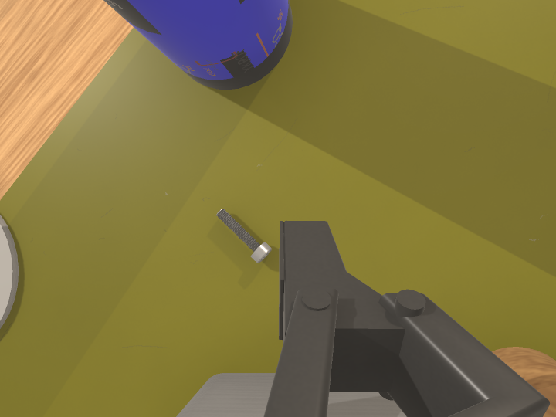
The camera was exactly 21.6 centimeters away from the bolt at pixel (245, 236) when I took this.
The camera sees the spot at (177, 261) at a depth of 22.9 centimeters.
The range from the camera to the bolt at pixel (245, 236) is 21.6 centimeters.
